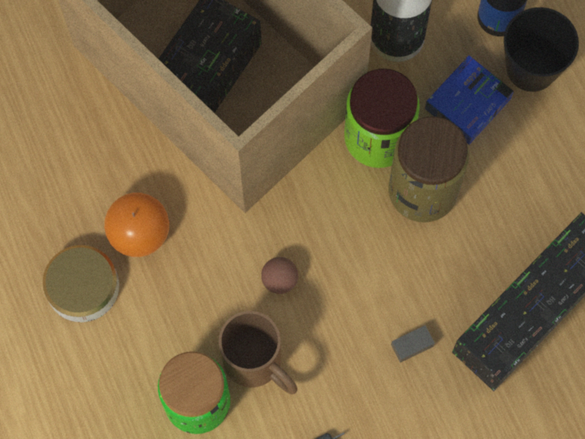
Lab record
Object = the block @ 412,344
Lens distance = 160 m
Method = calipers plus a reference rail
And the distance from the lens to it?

It looks closer to 1.83 m, so I'd double-check that 160 m.

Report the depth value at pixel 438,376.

around 1.84 m

